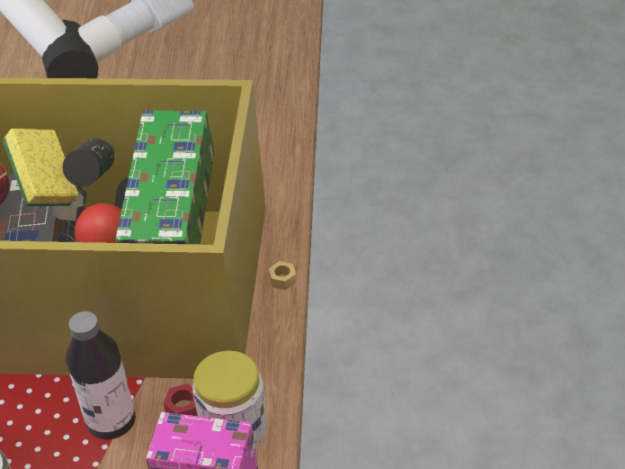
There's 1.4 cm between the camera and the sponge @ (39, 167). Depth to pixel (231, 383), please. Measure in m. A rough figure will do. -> 1.3 metres
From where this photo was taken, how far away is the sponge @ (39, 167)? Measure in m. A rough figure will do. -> That 1.4 cm doesn't fit this picture. I'd estimate 1.4 metres.
